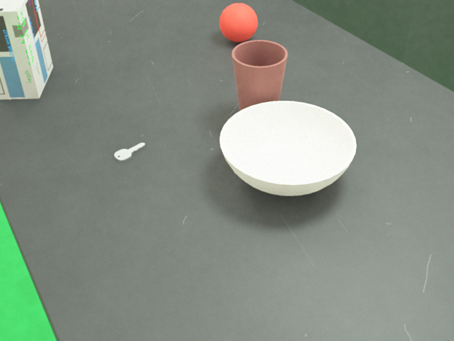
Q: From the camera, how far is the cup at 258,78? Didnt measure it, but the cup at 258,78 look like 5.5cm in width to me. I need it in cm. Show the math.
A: Physical size ≈ 6.8 cm
Edge pixels: (235, 77), (284, 71)
Apparent size = √((284 − 235)² + (77 − 71)²) = 49 px
Focal length ≈ 560 px
Distance from the camera = focal length × physical size ÷ apparent size = 560 × 6.8 ÷ 49 = 77.7 cm
